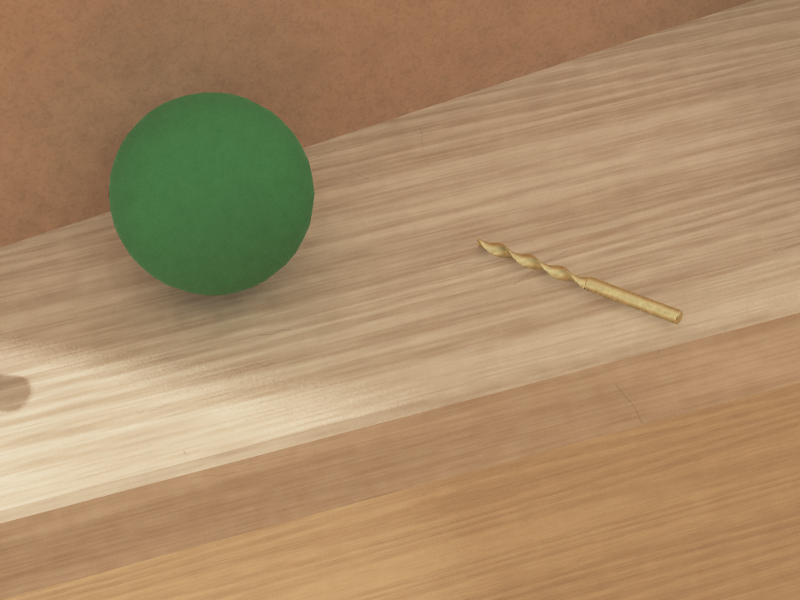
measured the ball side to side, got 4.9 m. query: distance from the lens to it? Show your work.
4.9 m can't be right, so I'll go by the picture.
Real size ≈ 4.9 cm
Endpoints: (139, 121), (283, 265)
Size in the image = √((283 - 139)² + (265 - 121)²) = 204 px
Focal length ≈ 1930 px
Depth = focal length · real size / size in the image = 1930 · 4.9 / 204 = 46.4 cm
